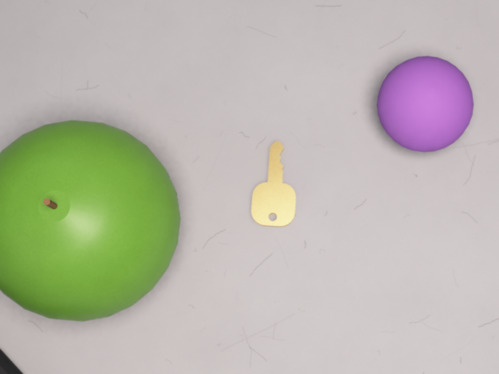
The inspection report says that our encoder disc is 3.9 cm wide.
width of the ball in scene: 4.2 cm
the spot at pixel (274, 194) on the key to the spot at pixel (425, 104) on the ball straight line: 8.2 cm
